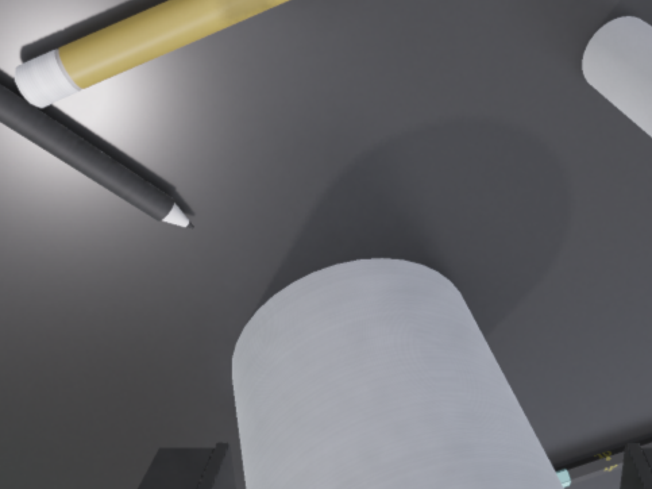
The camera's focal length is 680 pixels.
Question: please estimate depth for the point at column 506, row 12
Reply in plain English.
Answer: It's about 180 mm away.

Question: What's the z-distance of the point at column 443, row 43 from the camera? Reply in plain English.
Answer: Around 182 mm.

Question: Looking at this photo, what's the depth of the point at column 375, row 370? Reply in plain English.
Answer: Estimated at 187 mm.

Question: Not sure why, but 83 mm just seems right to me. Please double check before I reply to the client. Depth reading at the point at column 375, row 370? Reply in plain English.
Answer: Roughly 187 mm.

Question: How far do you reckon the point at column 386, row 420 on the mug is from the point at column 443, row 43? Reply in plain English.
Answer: Approximately 102 mm.

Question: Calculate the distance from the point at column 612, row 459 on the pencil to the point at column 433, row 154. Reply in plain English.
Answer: It's about 217 mm.

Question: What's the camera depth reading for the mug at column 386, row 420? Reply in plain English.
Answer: Depth: 174 mm.

